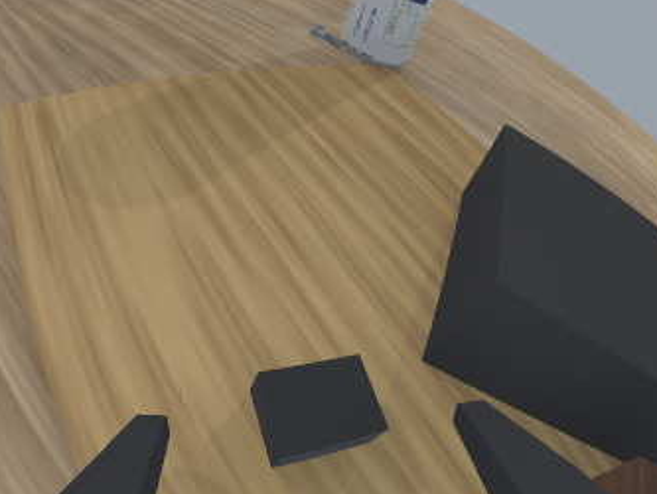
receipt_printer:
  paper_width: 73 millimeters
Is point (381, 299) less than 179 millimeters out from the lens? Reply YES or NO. YES
